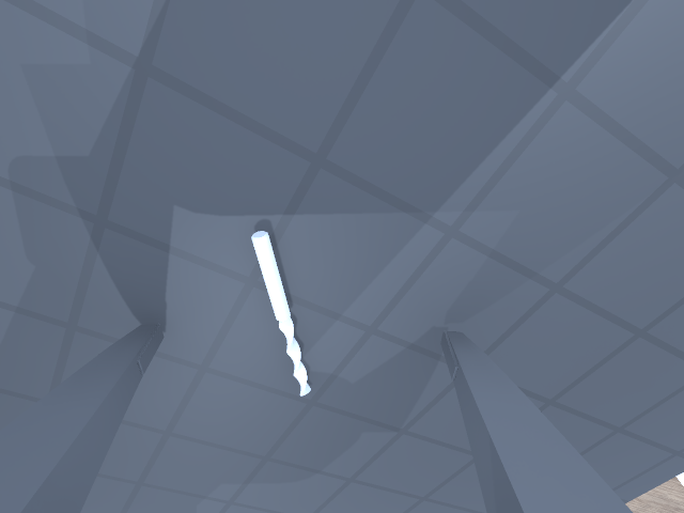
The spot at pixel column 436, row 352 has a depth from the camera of 15.6 centimeters.
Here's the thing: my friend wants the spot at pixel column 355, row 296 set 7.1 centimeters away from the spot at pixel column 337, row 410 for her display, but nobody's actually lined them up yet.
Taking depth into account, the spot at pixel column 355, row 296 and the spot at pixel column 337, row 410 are 6.6 centimeters apart.
